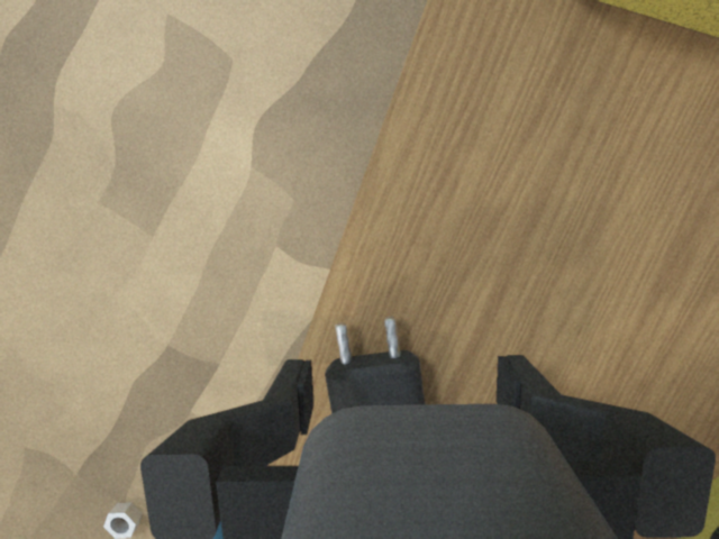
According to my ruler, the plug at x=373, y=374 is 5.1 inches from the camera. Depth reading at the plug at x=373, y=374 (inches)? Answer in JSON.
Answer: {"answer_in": 5.1}
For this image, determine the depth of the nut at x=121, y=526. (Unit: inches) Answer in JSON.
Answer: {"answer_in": 6.3}
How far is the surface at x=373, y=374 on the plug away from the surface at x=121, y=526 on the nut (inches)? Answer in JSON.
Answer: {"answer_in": 4.4}
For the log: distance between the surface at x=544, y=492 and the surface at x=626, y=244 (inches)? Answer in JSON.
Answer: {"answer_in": 4.1}
